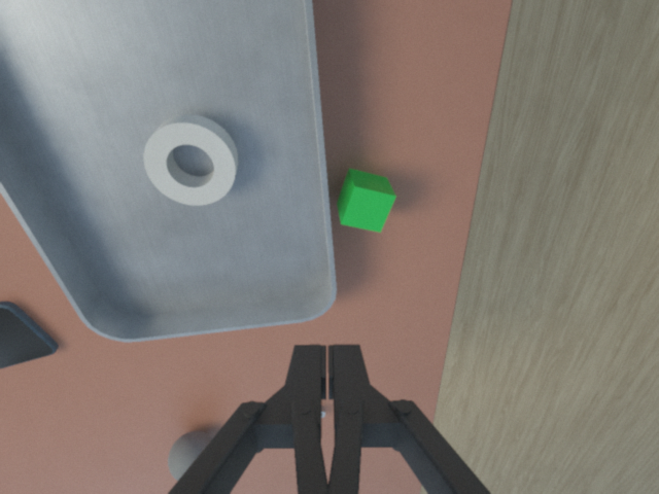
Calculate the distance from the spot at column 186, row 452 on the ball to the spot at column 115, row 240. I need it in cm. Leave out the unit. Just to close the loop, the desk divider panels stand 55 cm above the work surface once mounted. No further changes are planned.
27.7
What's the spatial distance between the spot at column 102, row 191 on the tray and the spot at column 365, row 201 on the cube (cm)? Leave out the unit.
19.9
